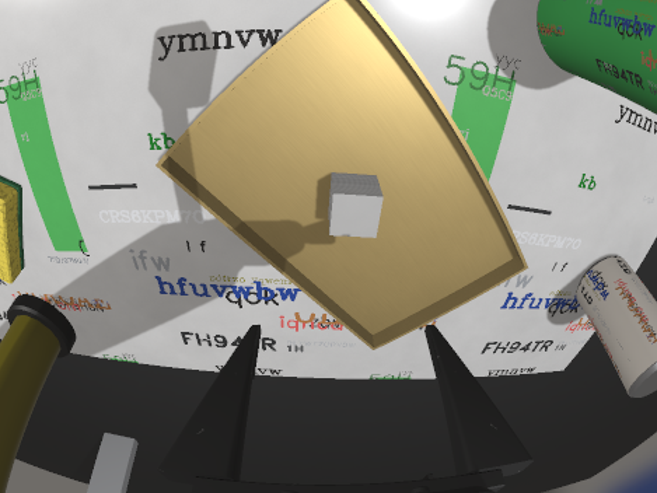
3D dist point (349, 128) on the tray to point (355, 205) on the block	4.7 cm
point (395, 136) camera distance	21 cm
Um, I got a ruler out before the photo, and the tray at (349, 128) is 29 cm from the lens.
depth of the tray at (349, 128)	29 cm
